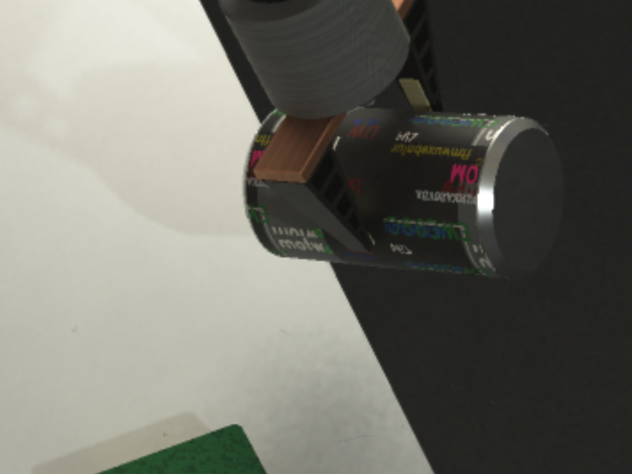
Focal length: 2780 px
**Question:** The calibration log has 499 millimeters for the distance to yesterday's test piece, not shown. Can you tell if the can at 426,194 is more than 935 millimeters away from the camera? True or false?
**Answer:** True.

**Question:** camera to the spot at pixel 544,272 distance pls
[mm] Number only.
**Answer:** 2433

